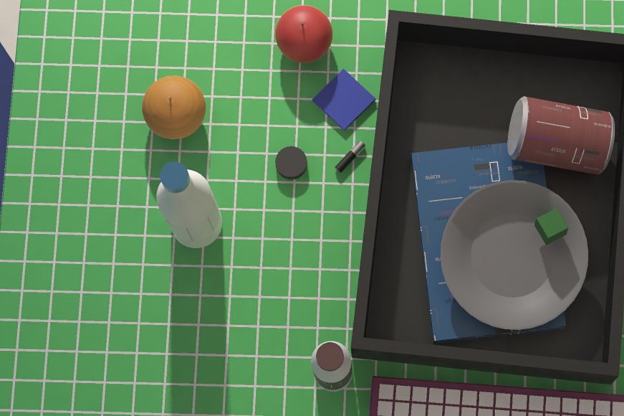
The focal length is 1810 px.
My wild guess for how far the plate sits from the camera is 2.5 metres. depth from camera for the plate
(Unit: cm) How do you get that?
Actual size ~ 16.9 cm
Edge pixels: (440, 254), (587, 254)
Apparent size = 587 - 440 = 147 px
Depth = focal length * actual size / apparent size = 1810 * 16.9 / 147 = 208.1 cm
